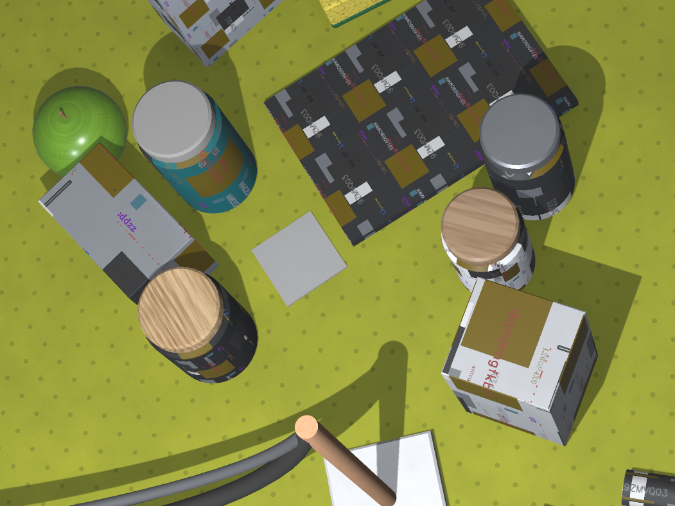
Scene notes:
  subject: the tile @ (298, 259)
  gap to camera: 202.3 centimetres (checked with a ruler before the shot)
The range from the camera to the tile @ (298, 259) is 202.3 centimetres.
